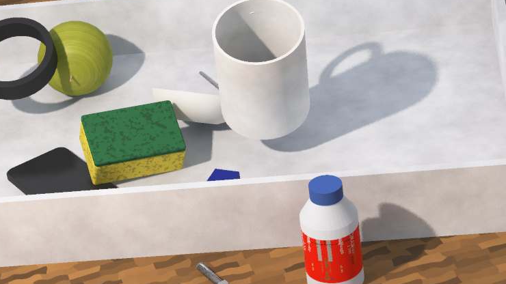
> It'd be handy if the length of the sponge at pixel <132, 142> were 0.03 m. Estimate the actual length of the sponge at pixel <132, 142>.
Along its longest axis, the sponge at pixel <132, 142> measures 0.1 m.
